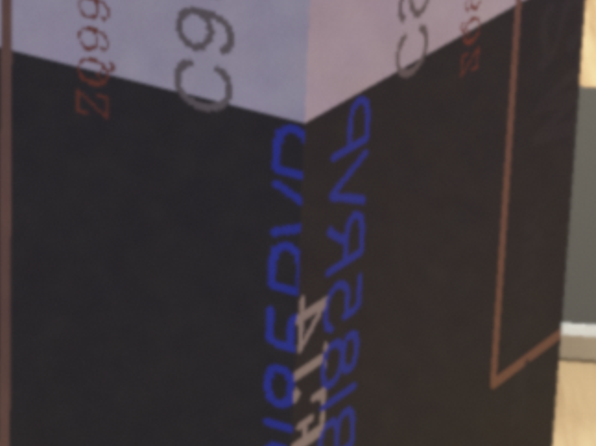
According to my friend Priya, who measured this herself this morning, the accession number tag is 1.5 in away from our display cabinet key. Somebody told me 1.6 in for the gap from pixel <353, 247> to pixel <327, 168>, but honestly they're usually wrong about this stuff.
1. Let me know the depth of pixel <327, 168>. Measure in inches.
18.1 in
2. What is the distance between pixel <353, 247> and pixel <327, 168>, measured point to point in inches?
0.7 in
